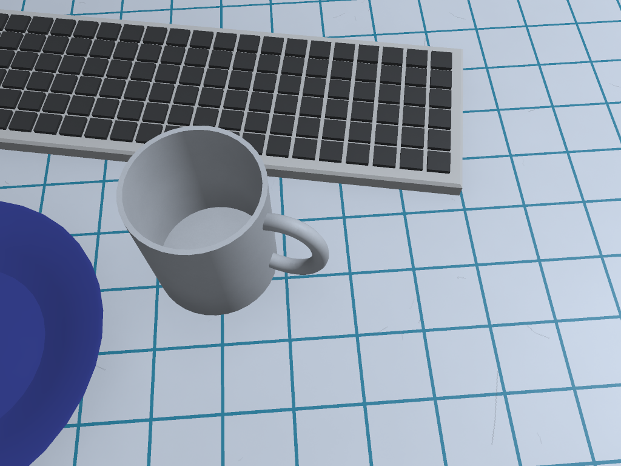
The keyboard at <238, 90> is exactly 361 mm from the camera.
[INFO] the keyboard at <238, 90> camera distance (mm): 361
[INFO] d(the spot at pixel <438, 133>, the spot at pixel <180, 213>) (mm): 155
